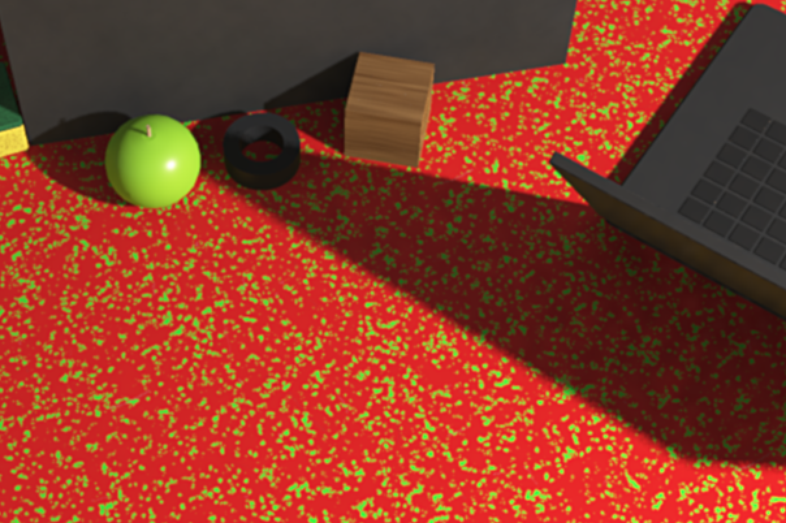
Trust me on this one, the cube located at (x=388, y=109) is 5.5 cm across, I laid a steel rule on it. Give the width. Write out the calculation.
Physical span = 5.5 cm, as given
So the width is 5.5 cm.
